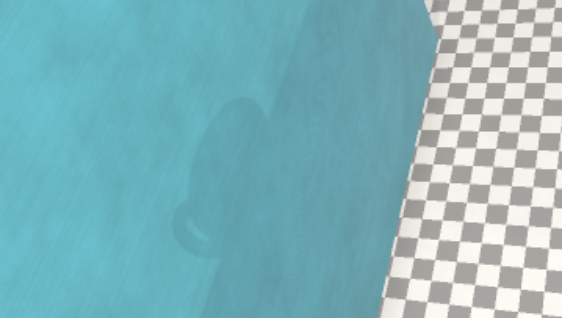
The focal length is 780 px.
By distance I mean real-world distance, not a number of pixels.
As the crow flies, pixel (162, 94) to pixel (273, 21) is 7 inches.
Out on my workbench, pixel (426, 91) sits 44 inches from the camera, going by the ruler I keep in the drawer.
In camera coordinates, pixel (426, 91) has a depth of 44 inches.
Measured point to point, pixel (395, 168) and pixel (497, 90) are 7.9 inches apart.
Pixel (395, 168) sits 39.7 inches from the camera.
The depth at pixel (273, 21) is 27.7 inches.
